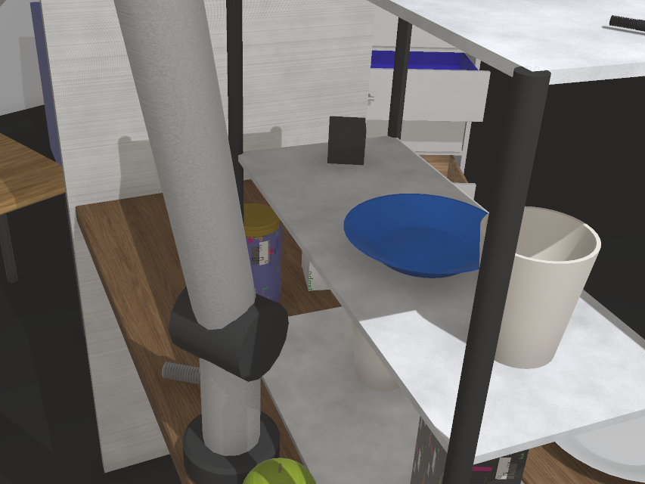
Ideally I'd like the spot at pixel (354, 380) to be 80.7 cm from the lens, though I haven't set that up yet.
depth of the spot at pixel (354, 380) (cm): 91.1
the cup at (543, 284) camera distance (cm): 50.4
